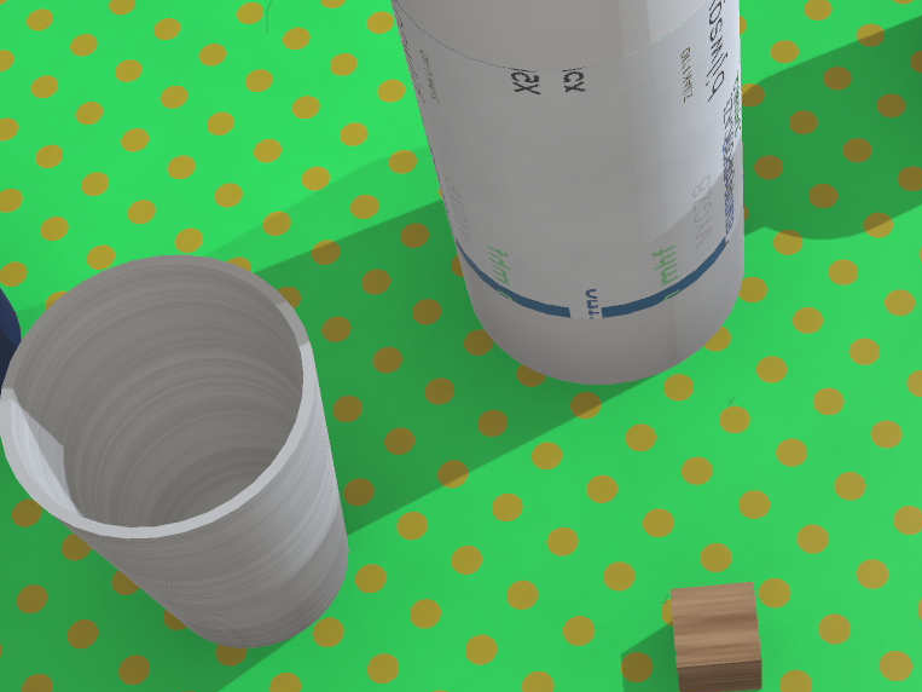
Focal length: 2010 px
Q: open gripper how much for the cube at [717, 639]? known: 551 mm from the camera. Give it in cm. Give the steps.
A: Depth = 55.1 cm (from the question)
Edge pixels: (674, 642), (758, 635)
Apparent span = sqrt((758 - 674)^2 + (642 - 635)^2) = 84 px
Actual span = depth * apparent span / focal length = 55.1 * 84 / 2010 = 2.3 cm
